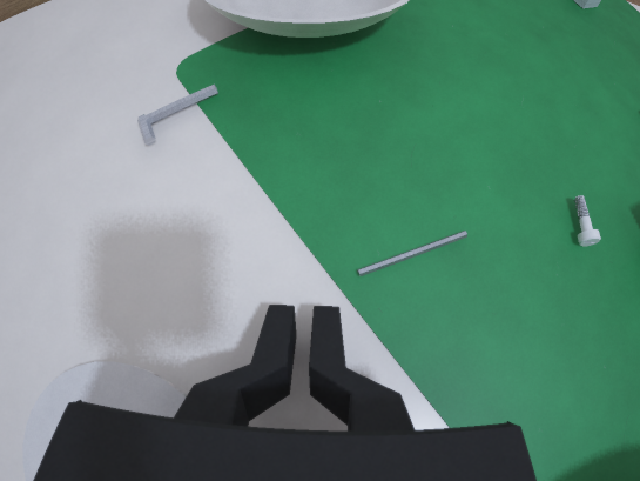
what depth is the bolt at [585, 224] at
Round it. Maybe 15 cm.
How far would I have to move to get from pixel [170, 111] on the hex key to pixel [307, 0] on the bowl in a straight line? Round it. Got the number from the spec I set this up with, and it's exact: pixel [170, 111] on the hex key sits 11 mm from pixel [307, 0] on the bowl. Roughly 11 cm. The 11 mm figure must have the wrong number or unit.
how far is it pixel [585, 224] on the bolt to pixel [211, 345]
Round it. Straight line: 17 cm.
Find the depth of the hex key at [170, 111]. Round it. Looks like 17 cm.
